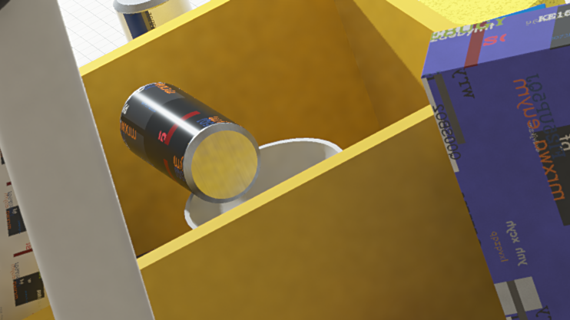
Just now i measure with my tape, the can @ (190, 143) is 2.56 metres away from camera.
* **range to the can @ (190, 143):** 2.56 metres
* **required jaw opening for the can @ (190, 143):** 0.05 metres
